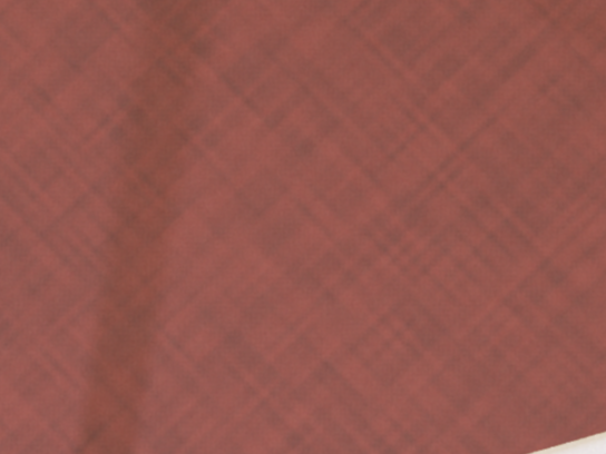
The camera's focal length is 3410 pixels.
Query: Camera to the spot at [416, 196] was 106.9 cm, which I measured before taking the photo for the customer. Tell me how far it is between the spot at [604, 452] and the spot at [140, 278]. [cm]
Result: 26.9
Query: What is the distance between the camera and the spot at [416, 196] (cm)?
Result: 106.9
